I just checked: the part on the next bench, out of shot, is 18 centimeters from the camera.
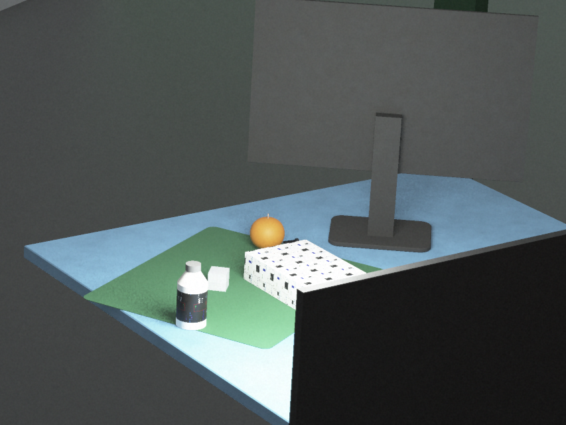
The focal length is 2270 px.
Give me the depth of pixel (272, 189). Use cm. 725 centimeters.
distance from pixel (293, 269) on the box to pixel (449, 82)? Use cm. 56 centimeters.
